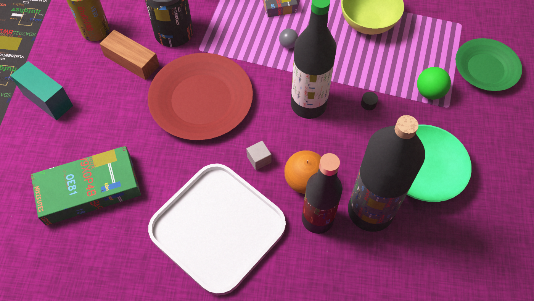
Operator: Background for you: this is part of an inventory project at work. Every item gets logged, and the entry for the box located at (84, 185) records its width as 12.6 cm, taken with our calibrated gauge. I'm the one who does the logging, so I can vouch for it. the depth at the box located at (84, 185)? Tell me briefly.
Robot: The camera is 127.7 cm from the box located at (84, 185).
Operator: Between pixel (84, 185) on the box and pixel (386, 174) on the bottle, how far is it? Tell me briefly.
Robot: It comes to 69.2 cm.
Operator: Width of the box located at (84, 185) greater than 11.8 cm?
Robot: yes
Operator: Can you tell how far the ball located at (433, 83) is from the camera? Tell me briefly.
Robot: The camera is 138.4 cm from the ball located at (433, 83).
